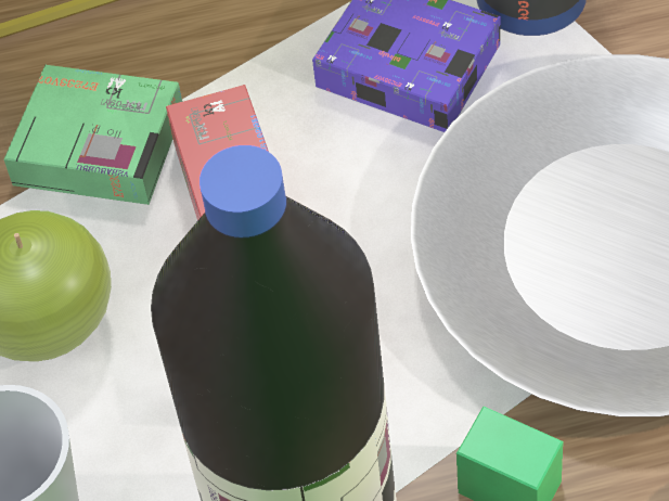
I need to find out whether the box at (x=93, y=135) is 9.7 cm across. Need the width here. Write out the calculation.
Depth ≈ 104.6 cm
Edges: (19, 123), (170, 144)
Apparent span = √((170 - 19)² + (144 - 123)²) = 152 px
Focal length ≈ 1840 px
Physical span = depth × apparent span / focal length = 104.6 × 152 / 1840 = 8.6 cm
